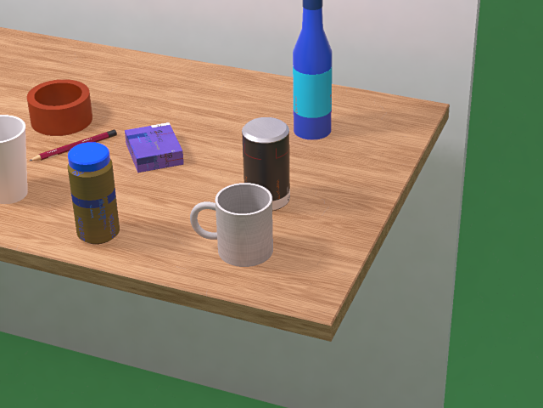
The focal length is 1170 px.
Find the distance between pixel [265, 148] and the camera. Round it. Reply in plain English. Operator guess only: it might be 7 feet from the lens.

Around 5 feet.

